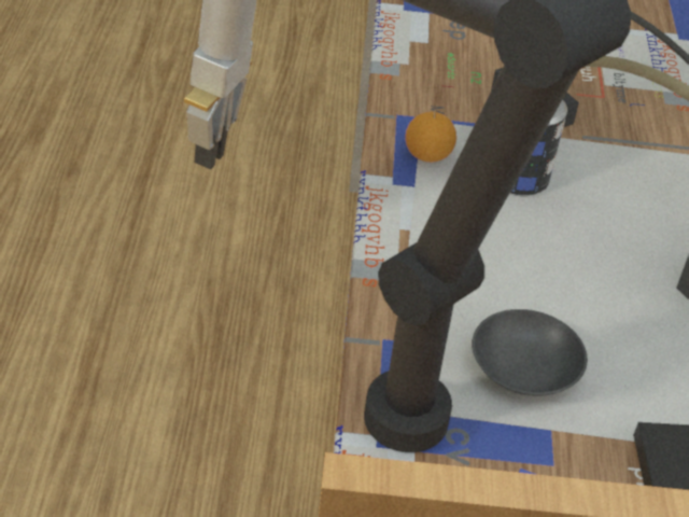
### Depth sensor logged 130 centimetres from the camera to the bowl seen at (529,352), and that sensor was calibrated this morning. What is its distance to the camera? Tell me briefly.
It's 130 centimetres.

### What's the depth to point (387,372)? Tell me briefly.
122 centimetres from the camera.

